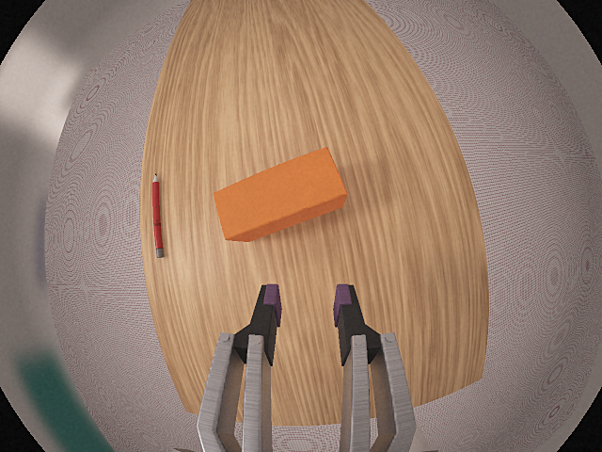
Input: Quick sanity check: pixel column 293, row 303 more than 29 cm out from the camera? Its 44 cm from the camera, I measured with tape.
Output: Yes.
